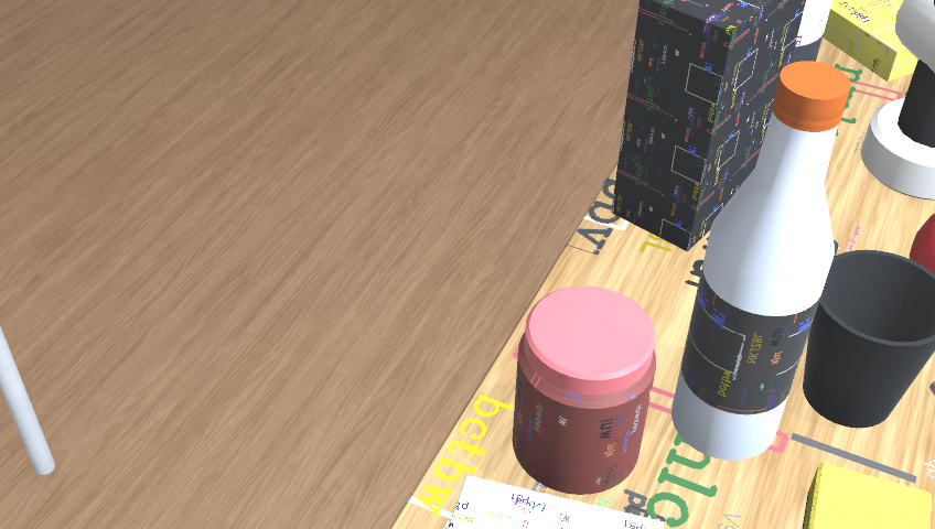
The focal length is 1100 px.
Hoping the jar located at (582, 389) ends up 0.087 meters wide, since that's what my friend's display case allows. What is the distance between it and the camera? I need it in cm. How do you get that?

Physical size ≈ 6.8 cm
Opposite edges: (516, 384), (650, 396)
Apparent size = √((650 − 516)² + (396 − 384)²) = 135 px
Depth = focal length × physical size / apparent size = 1100 × 6.8 / 135 = 55.4 cm
